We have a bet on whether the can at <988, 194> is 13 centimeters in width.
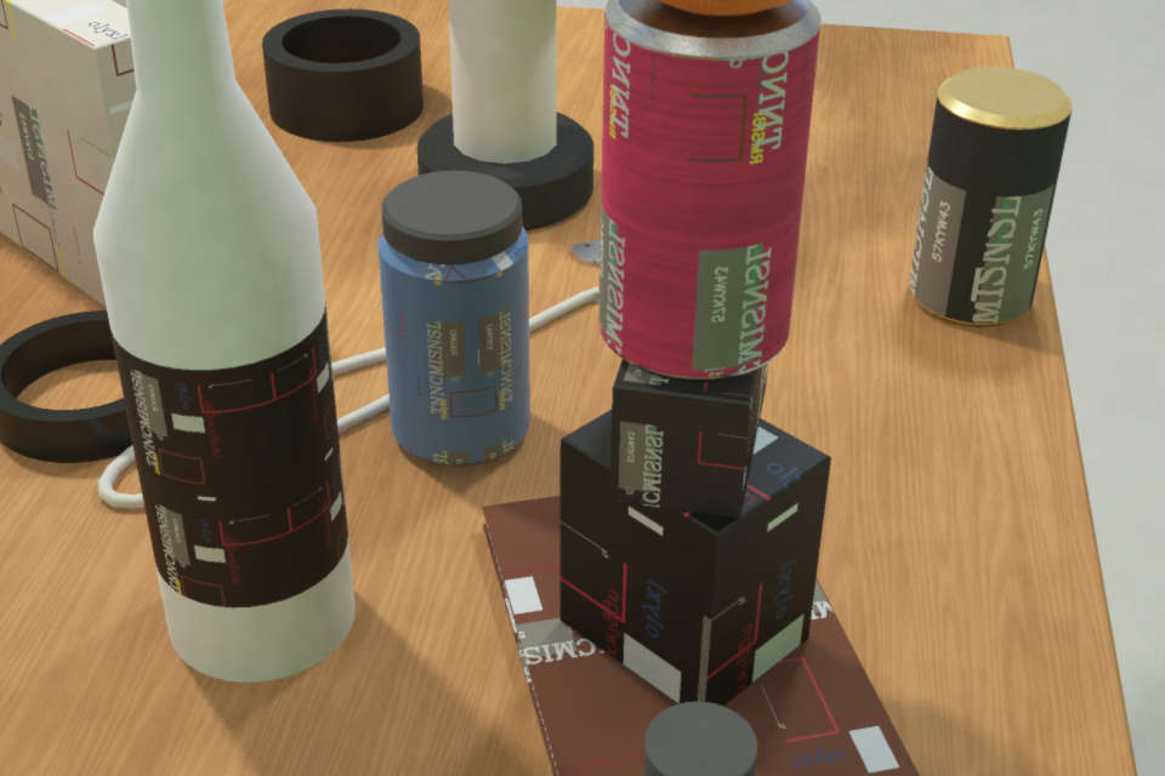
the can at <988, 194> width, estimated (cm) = 6
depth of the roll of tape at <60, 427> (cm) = 73
